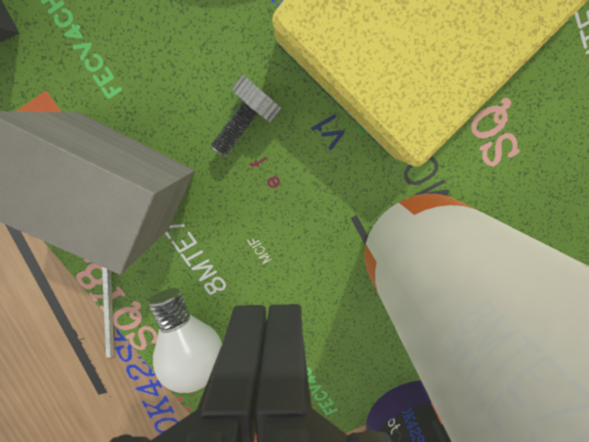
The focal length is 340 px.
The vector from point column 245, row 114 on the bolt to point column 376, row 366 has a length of 14 centimeters.
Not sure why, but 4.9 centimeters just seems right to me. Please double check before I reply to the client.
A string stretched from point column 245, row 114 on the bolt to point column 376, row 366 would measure 14 centimeters.
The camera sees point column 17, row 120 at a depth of 10.1 centimeters.
